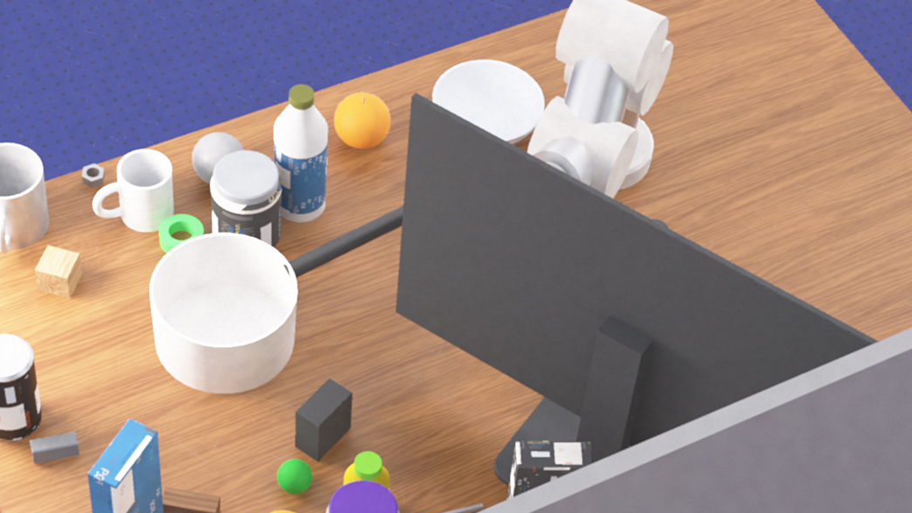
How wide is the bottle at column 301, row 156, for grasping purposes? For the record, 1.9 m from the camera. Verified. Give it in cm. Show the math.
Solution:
Depth ≈ 190.0 cm, as given
Opposite edges: (274, 153), (326, 153)
Apparent size = 326 − 274 = 52 px
Focal length ≈ 2180 px
True size = depth × apparent size / focal length = 190.0 × 52 / 2180 = 4.5 cm
